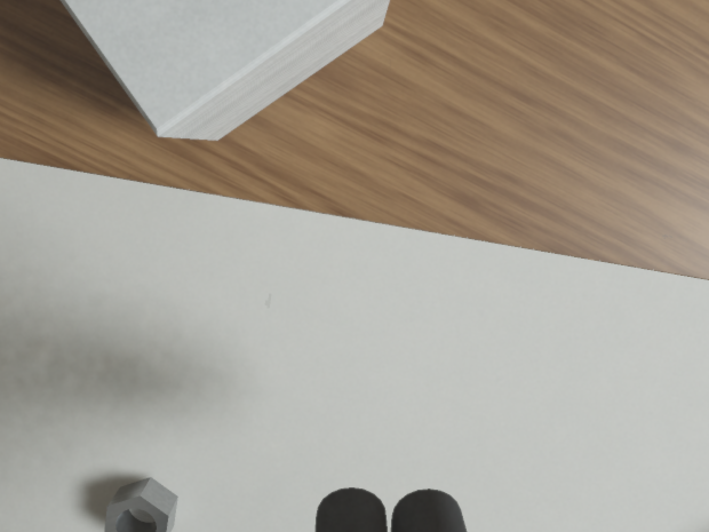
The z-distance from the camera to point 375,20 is 0.11 m.
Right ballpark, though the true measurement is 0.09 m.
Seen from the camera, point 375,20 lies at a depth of 0.09 m.
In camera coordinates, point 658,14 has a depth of 0.1 m.
